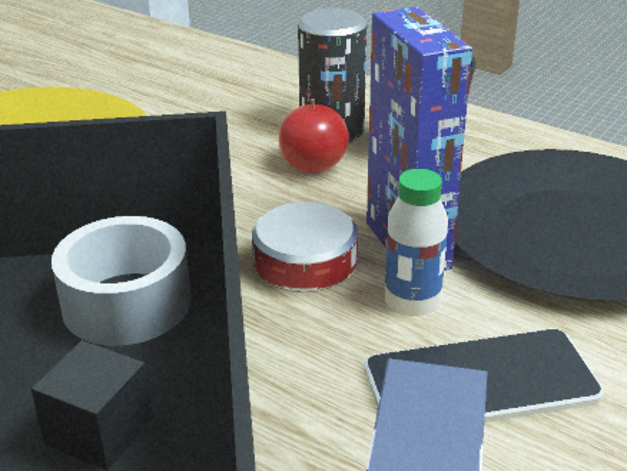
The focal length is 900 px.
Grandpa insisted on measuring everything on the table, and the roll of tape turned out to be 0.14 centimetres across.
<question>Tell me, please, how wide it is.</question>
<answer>About 9.3 centimetres, going by the photo. Is 0.14 centimetres a typo?</answer>
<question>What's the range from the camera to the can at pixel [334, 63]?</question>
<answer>85.1 centimetres</answer>
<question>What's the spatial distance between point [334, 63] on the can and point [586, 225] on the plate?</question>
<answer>27.3 centimetres</answer>
